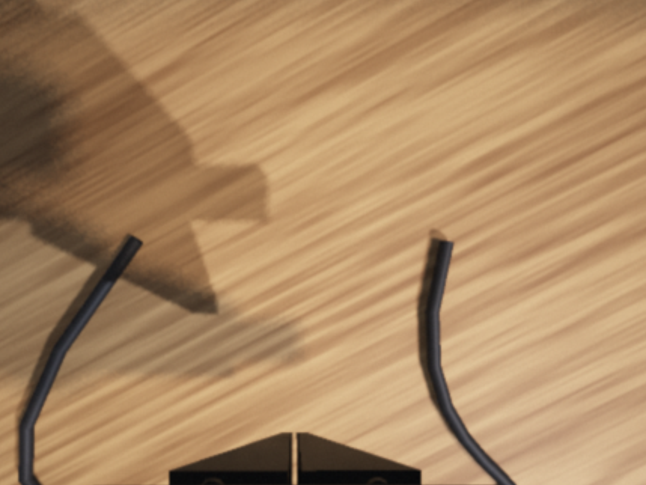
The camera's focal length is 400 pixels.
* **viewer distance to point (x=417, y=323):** 17.7 centimetres
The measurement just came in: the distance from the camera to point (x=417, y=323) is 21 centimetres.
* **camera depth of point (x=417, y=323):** 21 centimetres
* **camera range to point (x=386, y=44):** 21.4 centimetres
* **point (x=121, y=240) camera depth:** 20.2 centimetres
